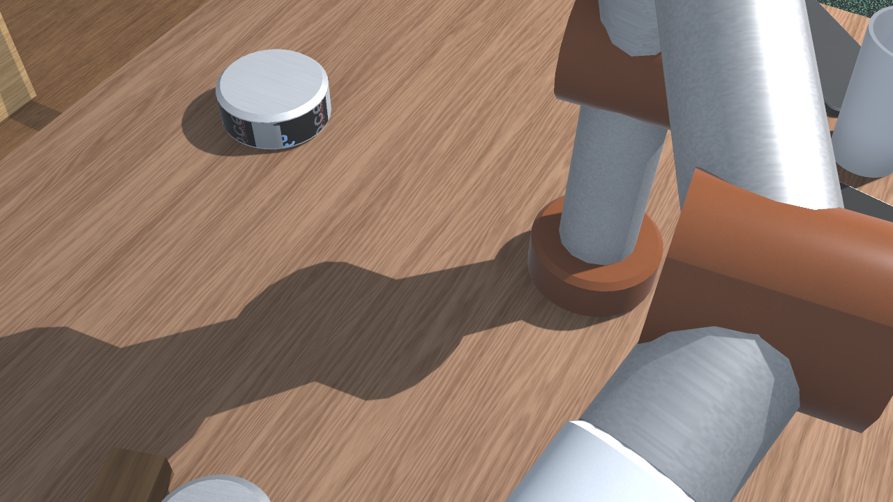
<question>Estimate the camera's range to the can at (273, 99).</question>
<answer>65.3 centimetres.</answer>
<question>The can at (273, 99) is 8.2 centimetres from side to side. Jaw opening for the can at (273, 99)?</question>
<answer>8.2 centimetres.</answer>
